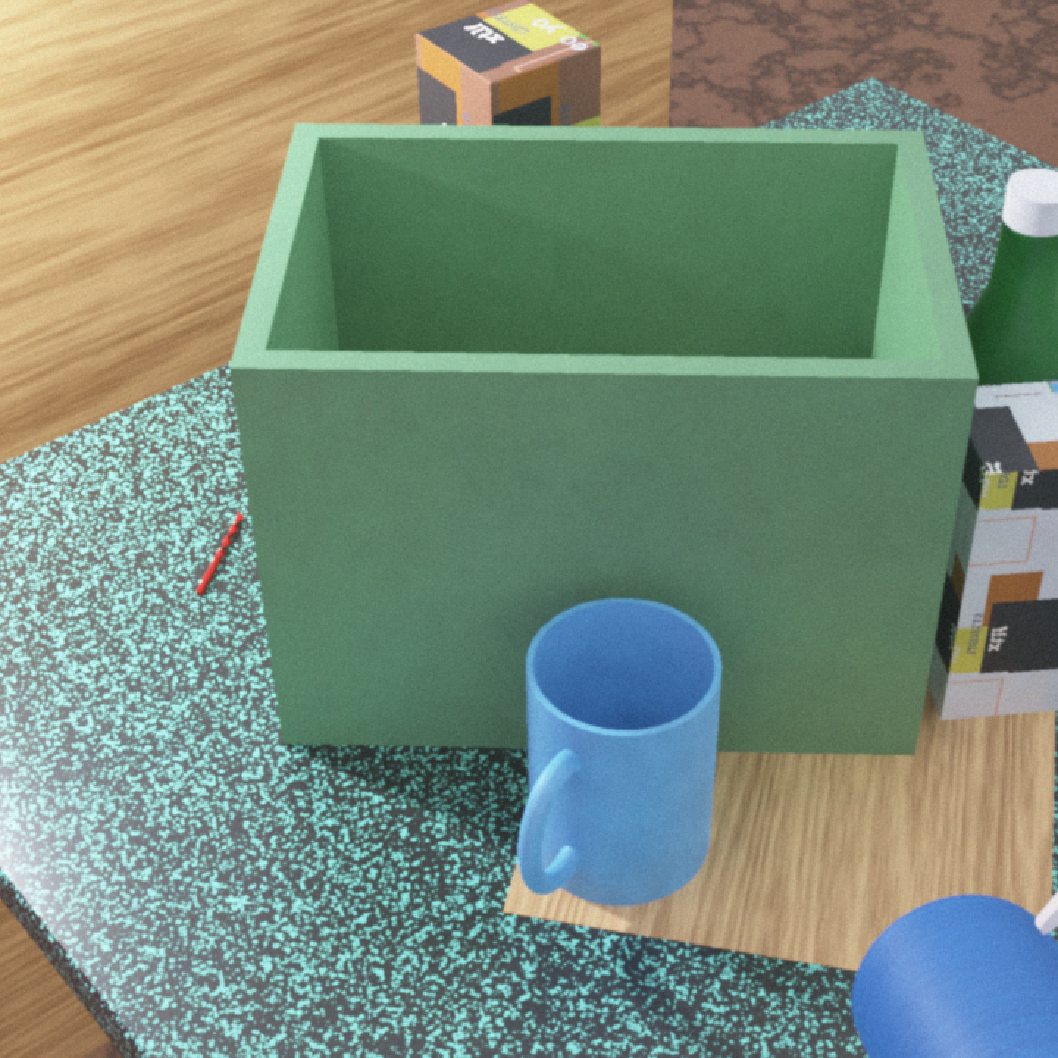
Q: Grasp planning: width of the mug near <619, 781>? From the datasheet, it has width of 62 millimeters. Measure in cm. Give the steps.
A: Real size ~ 6.2 cm (given)
There's nothing to calculate: the width is 6.2 cm.
